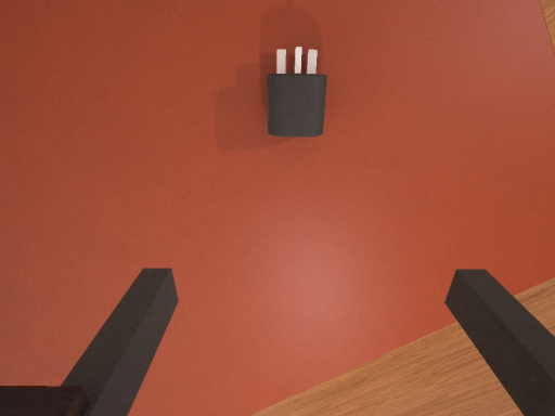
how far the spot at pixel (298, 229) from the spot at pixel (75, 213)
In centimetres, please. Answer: about 21.2cm
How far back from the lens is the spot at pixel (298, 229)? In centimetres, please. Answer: about 26.8cm
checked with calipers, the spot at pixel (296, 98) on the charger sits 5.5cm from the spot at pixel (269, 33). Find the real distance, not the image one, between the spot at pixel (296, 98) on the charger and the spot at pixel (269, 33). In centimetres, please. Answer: 5.5cm
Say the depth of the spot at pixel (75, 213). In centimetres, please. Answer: about 25.8cm
